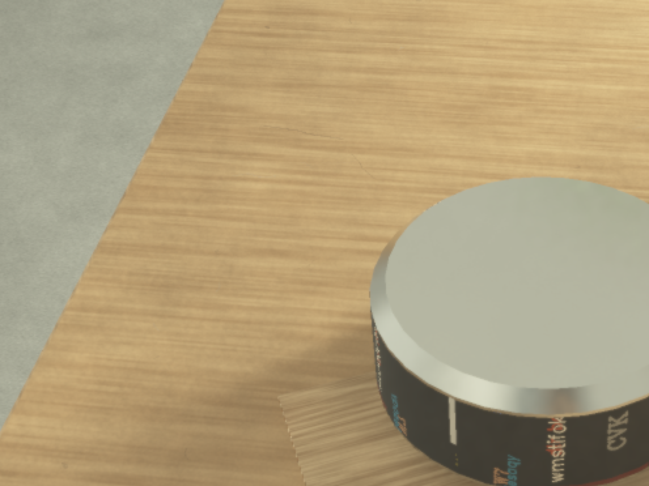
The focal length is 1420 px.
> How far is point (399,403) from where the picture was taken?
33.8 cm
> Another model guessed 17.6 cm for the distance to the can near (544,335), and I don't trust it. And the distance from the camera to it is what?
32.4 cm
